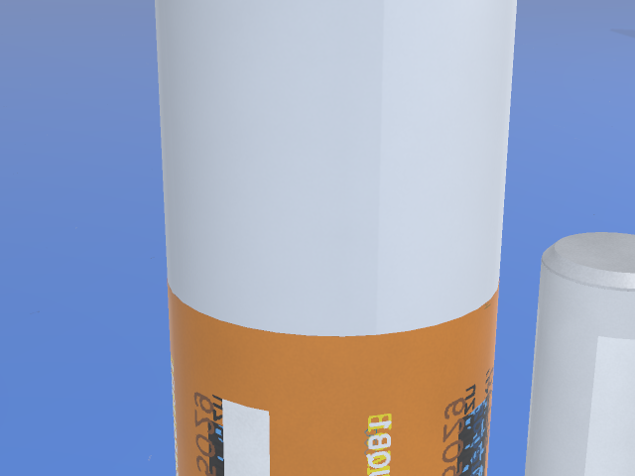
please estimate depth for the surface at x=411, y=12 20.4 centimeters.
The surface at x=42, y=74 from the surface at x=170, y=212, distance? 145.6 centimeters.
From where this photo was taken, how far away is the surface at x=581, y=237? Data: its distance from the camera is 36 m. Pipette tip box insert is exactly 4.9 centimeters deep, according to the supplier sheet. Roughly 36.2 centimeters. The 36 m figure must have the wrong number or unit.
